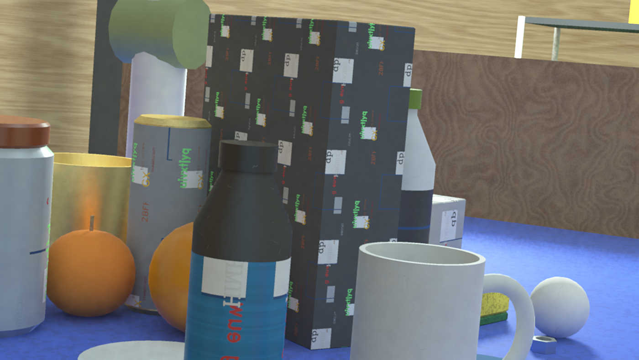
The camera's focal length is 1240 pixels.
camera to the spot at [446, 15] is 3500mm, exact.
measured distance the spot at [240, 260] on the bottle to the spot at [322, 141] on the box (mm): 160
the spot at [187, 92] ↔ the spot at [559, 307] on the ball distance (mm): 772
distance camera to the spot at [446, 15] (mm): 3500
